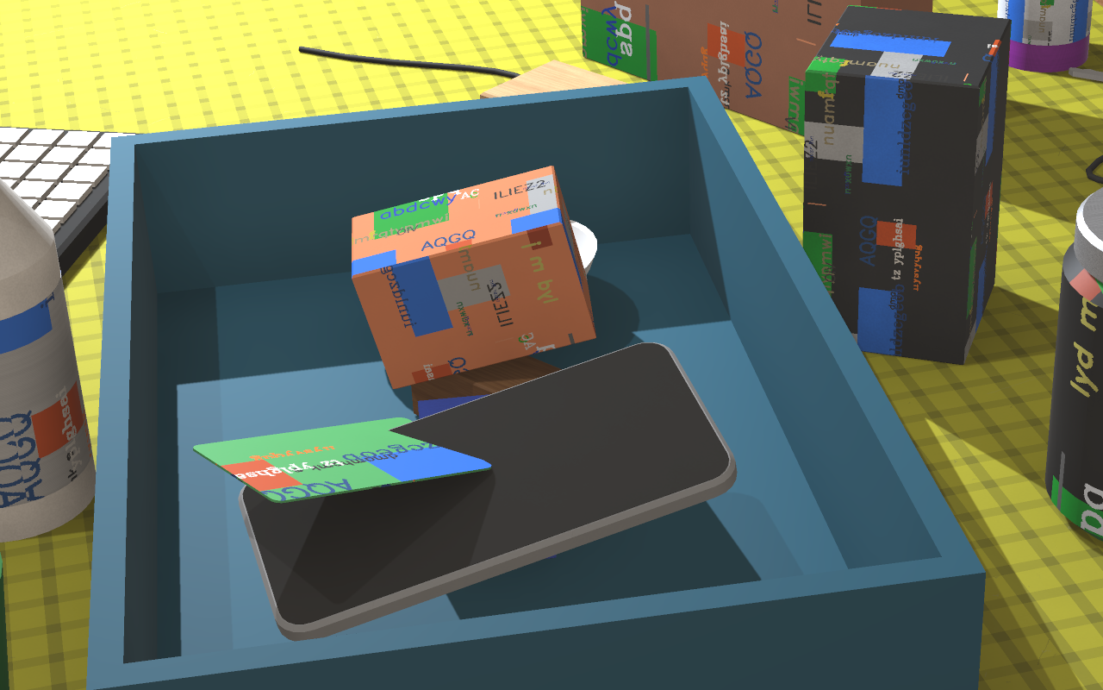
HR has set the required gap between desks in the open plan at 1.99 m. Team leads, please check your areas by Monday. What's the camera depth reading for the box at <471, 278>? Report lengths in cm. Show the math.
Actual size ≈ 8.3 cm
Edges: (362, 306), (578, 250)
Size in the image = sqrt((578 - 362)^2 + (306 - 250)^2) = 223 px
Focal length ≈ 2190 px
Distance = focal length * actual size / size in the image = 2190 * 8.3 / 223 = 81.5 cm
